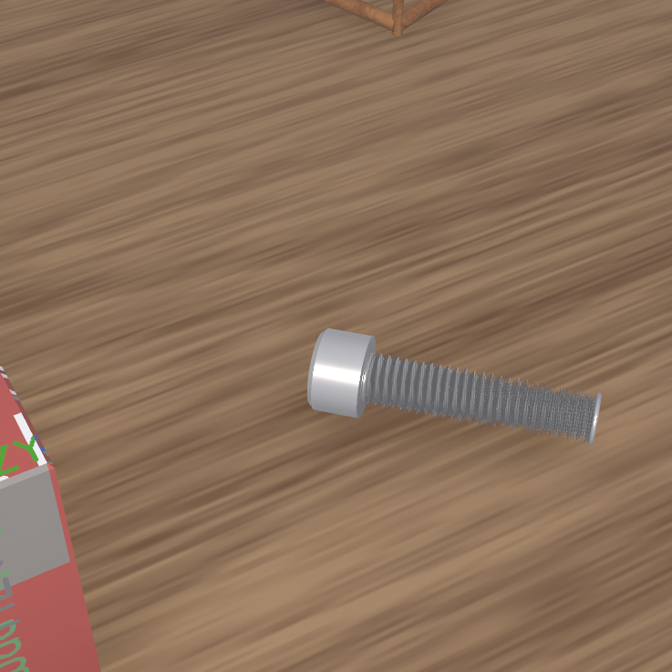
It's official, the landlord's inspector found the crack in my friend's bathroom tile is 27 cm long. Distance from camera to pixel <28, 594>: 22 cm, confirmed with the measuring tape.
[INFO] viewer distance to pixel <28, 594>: 22 cm
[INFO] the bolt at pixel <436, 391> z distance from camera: 28.9 cm
